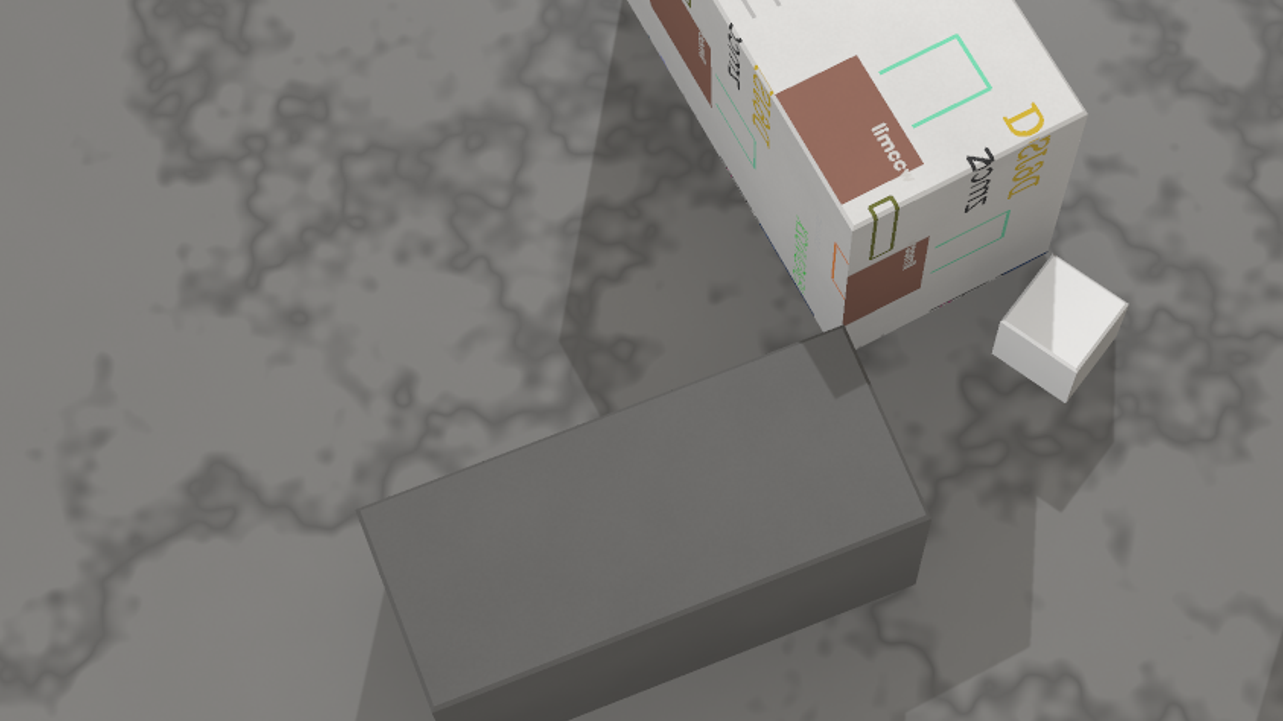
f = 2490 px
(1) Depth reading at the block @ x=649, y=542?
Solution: 538 millimeters.
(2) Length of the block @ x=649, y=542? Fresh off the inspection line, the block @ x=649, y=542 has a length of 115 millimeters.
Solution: 115 millimeters.
